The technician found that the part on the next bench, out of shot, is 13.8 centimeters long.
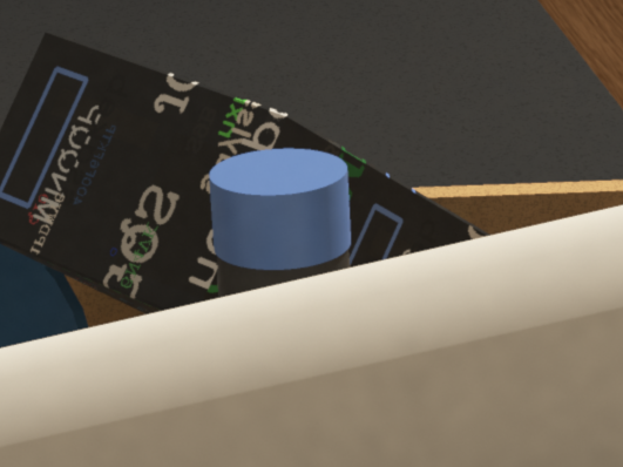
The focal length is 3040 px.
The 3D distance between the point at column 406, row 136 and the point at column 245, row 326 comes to 86.5 centimeters.
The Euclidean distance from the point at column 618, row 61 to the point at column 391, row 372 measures 301.2 centimeters.
